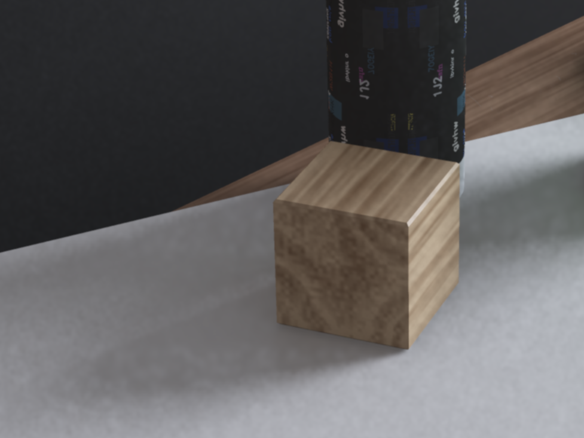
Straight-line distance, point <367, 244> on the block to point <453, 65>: 10.8 cm.
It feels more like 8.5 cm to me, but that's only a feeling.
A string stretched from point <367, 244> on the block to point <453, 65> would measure 10.8 cm.
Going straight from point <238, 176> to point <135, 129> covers 9.8 cm.
